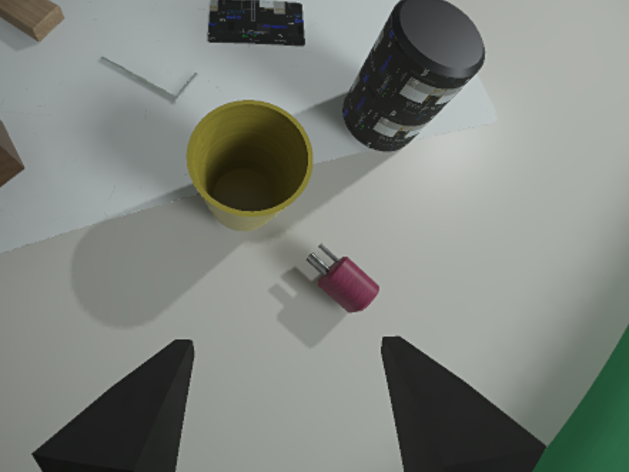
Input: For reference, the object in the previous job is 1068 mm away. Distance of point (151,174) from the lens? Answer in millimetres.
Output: about 300 mm
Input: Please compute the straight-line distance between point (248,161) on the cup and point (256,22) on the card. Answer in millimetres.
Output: about 145 mm
